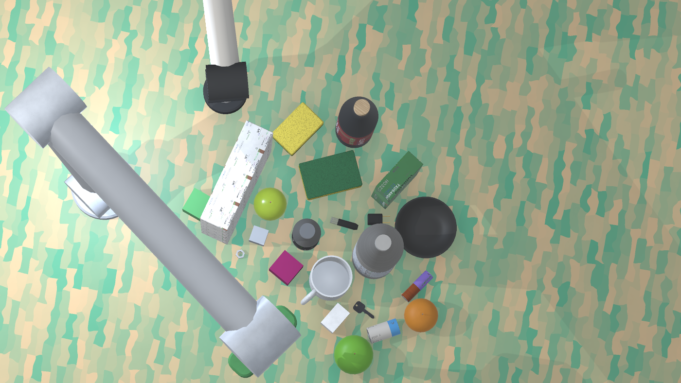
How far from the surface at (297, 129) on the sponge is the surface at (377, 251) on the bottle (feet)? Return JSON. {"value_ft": 1.3}
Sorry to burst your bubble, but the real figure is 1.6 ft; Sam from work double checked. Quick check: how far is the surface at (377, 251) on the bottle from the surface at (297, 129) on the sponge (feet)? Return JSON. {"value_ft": 1.6}
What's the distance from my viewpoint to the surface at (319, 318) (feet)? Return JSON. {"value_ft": 19.7}
